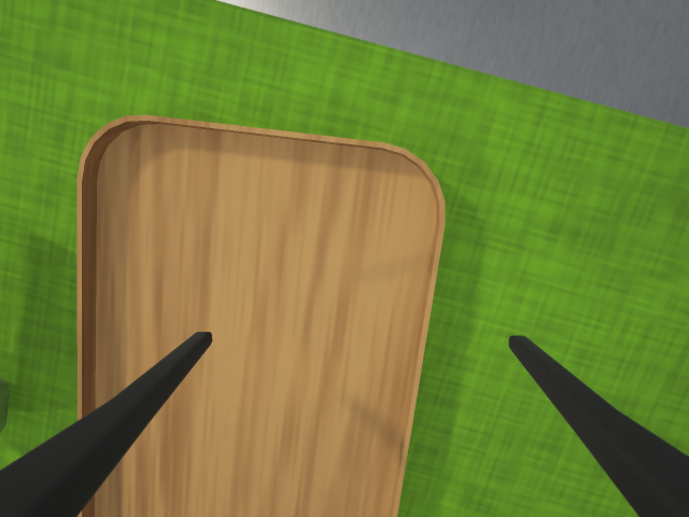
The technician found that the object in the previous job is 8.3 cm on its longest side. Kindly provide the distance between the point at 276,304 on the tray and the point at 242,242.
3.1 cm
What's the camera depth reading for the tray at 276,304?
18.3 cm
